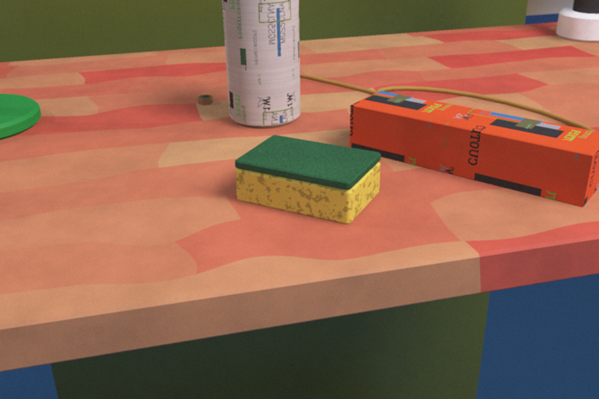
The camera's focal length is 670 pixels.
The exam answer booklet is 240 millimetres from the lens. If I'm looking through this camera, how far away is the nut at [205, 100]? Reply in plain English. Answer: About 665 millimetres.
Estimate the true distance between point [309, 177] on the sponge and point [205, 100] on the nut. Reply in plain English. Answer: I get 265 millimetres.
